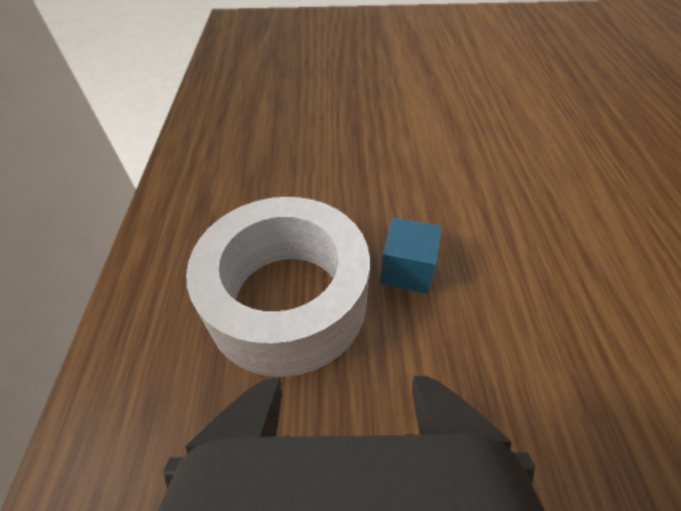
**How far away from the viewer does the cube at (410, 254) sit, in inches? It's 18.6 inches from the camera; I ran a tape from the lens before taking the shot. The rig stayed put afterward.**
18.6 inches

